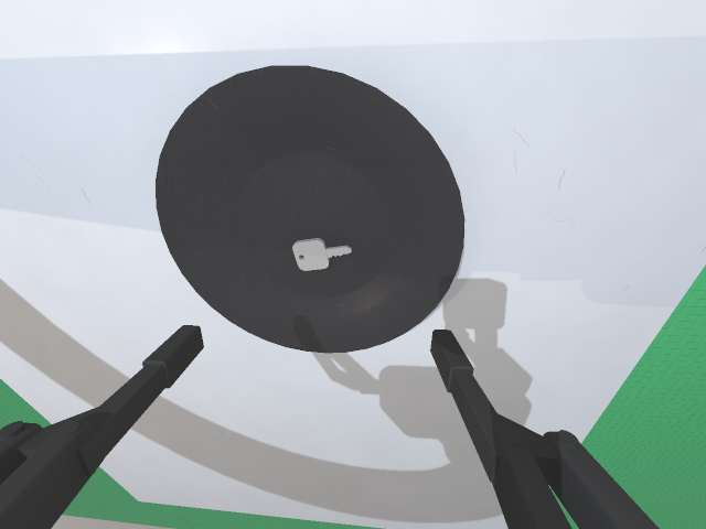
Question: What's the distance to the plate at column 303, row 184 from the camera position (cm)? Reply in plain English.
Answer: Looks like 17.8 centimetres.

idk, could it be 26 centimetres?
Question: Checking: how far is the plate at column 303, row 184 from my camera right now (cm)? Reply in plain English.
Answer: The depth is 17.8 centimetres.

